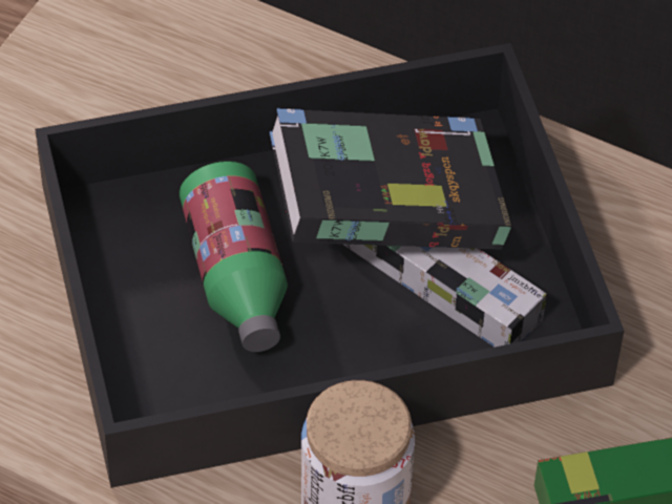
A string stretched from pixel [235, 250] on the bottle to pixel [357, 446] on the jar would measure 0.23 metres.
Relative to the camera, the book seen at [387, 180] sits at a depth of 1.85 metres.
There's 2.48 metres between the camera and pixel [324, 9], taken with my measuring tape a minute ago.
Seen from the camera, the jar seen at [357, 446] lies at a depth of 1.7 metres.
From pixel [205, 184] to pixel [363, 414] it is 0.28 metres.
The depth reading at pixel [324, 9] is 2.48 metres.
